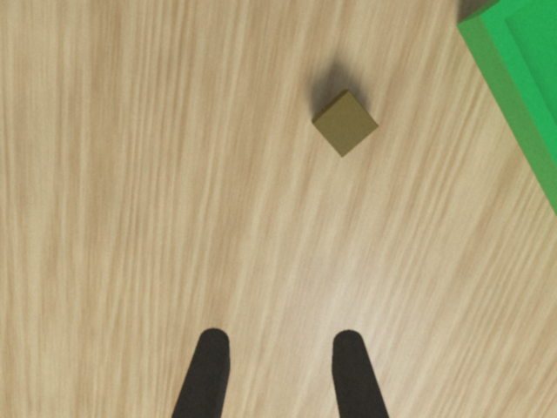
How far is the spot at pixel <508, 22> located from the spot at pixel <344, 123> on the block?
9.4 cm.
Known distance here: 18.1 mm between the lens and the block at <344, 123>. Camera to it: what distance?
About 18.1 cm, going by the photo. Is 18.1 mm a typo?
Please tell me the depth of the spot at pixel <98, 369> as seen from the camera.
27.1 cm.
